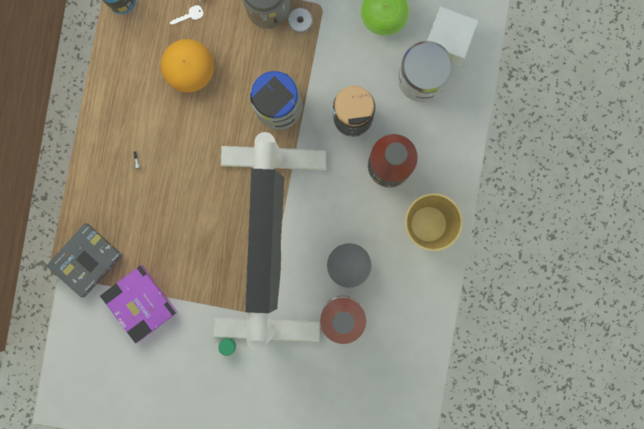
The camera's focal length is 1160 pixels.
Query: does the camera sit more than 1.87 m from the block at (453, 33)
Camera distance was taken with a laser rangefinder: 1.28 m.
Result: no
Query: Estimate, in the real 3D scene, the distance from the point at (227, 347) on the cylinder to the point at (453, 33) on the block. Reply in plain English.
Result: Straight line: 0.43 m.
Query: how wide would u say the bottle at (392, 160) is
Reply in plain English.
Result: 0.05 m
